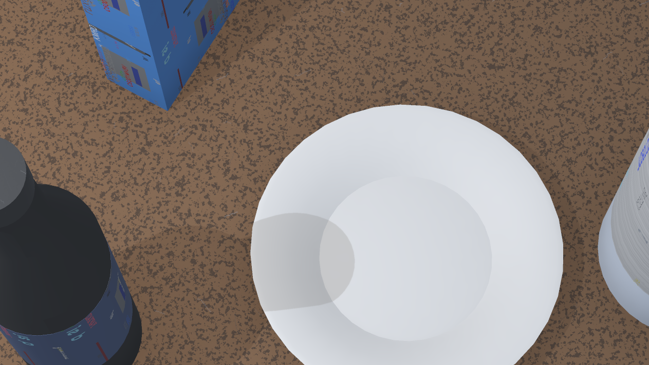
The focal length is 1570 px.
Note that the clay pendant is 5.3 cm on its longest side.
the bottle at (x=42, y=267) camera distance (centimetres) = 61.8
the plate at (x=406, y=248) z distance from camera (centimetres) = 79.1
